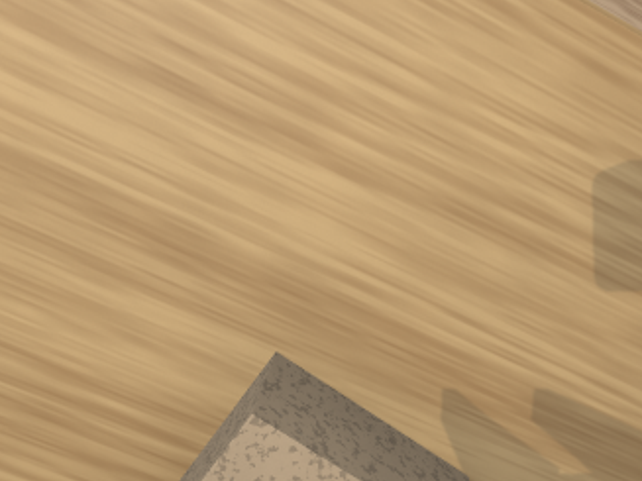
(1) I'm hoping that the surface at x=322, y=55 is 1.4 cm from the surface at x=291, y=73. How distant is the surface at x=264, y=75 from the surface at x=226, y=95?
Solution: 1.6 cm
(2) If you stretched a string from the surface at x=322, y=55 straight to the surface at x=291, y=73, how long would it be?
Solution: 1.3 cm
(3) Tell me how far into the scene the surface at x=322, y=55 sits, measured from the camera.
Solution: 24.7 cm
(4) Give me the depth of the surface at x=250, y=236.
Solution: 26.4 cm
